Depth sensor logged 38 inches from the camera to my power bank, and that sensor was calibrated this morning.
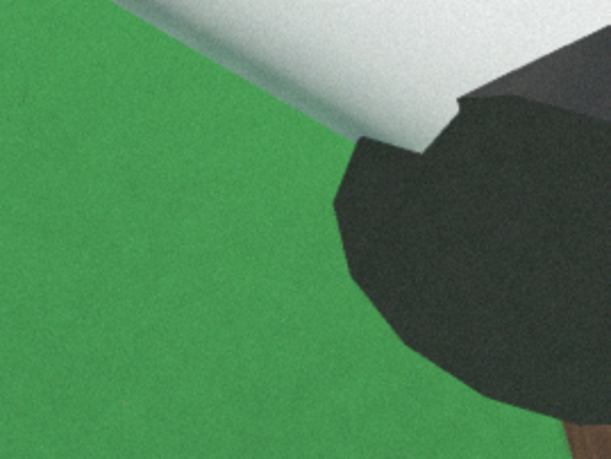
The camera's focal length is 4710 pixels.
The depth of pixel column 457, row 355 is 34 inches.
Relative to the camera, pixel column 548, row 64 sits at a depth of 32 inches.
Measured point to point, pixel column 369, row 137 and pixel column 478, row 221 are 1 inch apart.
